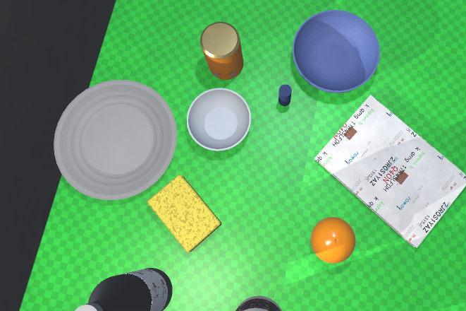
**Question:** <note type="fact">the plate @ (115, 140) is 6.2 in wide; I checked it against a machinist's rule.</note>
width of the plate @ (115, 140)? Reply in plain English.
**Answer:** The true width of the plate @ (115, 140) is 6.2 in.

